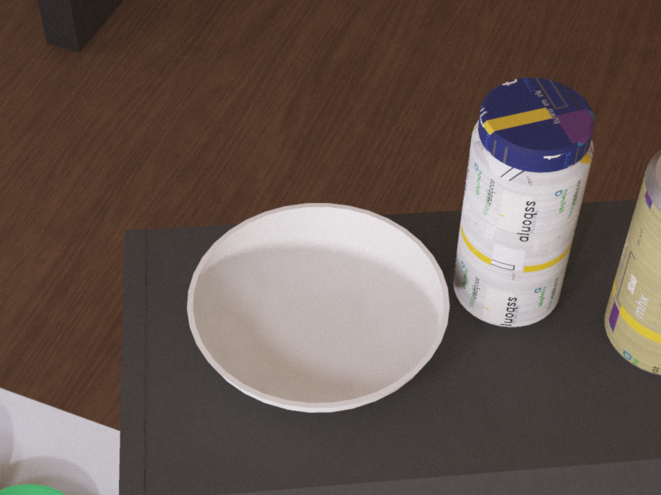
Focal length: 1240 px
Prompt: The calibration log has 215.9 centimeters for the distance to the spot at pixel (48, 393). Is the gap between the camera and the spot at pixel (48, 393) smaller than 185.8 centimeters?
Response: no

